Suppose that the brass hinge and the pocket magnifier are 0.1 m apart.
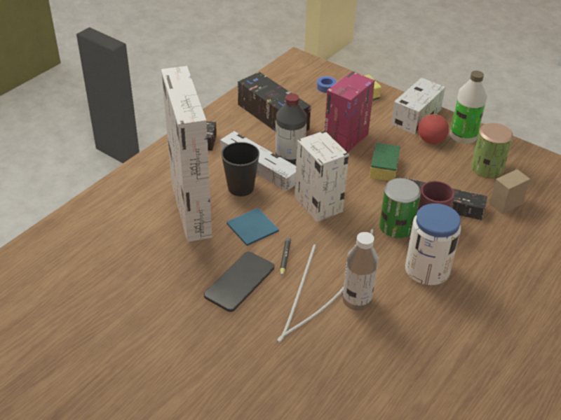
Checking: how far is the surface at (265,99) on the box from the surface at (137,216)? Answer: 0.4 m
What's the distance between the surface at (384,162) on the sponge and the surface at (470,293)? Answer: 0.4 m
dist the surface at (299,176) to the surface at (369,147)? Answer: 0.3 m
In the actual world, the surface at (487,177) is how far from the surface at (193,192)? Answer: 0.7 m
